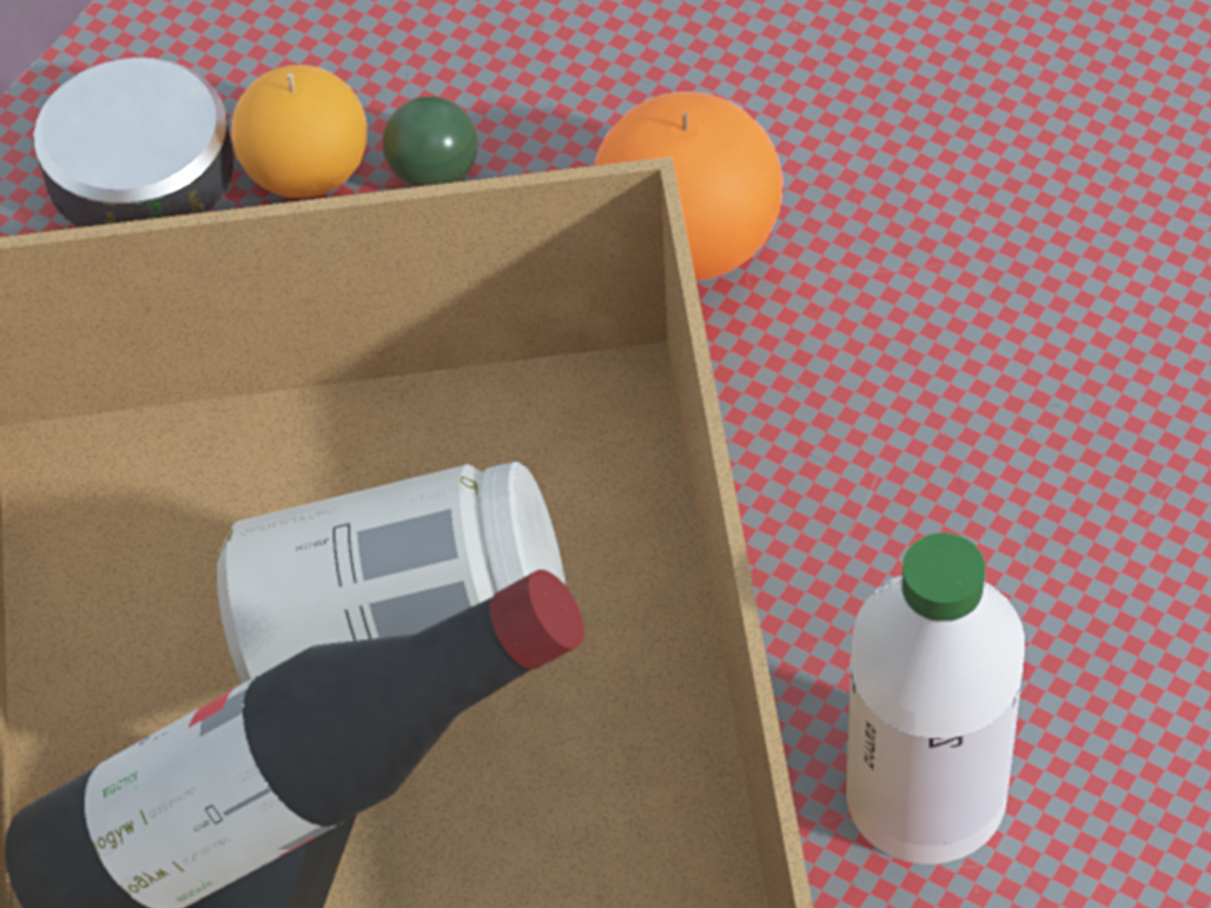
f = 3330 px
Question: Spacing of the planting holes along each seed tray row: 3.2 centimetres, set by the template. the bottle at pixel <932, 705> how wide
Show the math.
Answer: Distance from the camera ≈ 123.6 cm
Edges: (851, 693), (1018, 702)
Size in the image = √((1018 - 851)² + (702 - 693)²) = 167 px
True size = distance from the camera × size in the image / focal length = 123.6 × 167 / 3330 = 6.2 cm
